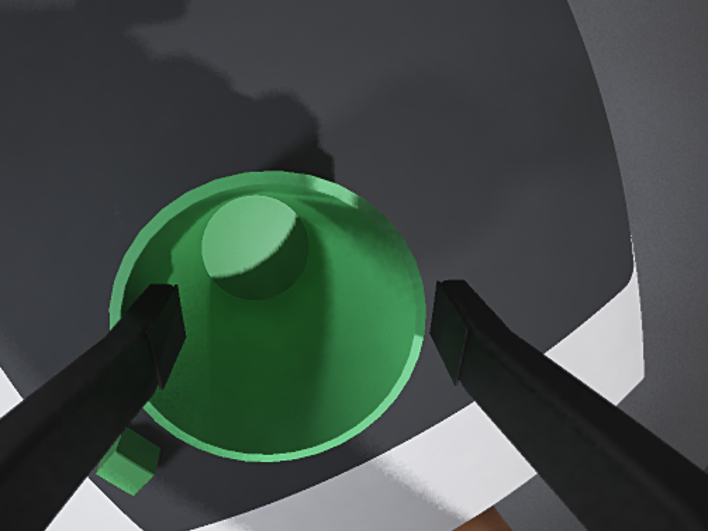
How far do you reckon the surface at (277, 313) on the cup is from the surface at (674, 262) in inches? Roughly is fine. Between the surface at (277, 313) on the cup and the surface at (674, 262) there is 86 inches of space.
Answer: 86 inches.
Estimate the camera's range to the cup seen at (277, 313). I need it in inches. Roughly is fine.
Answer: Approx. 7 inches.
